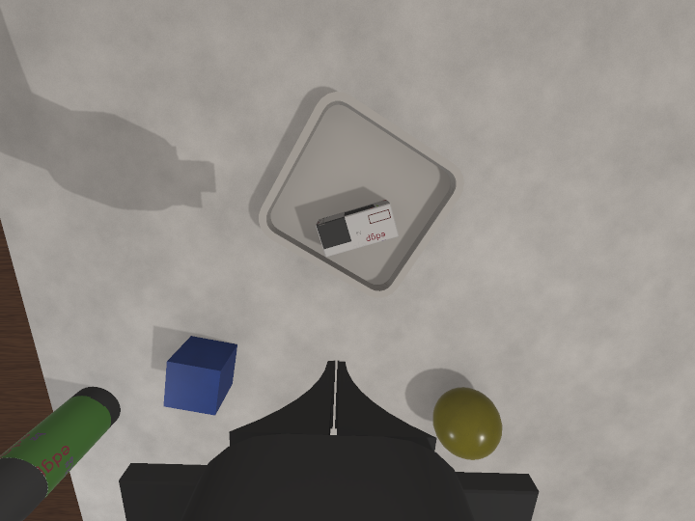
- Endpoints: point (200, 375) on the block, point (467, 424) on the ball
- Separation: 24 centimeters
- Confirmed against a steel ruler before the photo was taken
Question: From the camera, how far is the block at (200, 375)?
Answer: The distance between the lens and the block at (200, 375) is 30.1 centimeters.

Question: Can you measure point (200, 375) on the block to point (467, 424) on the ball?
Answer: Between point (200, 375) on the block and point (467, 424) on the ball, the distance is 24 centimeters.

